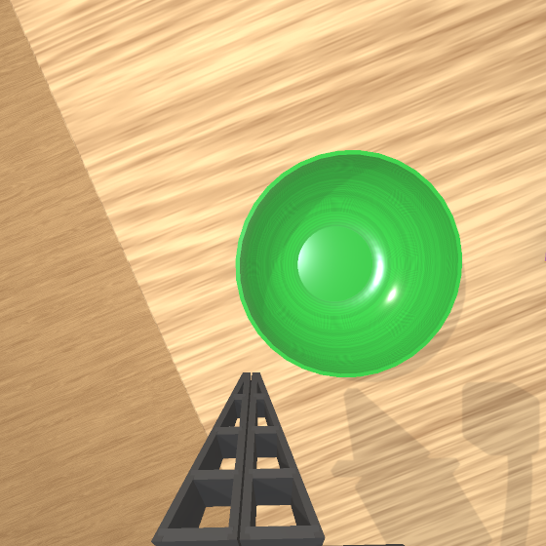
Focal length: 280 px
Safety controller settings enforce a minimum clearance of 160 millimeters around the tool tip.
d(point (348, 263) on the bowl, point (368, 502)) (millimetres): 231
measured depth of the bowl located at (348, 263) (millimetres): 246
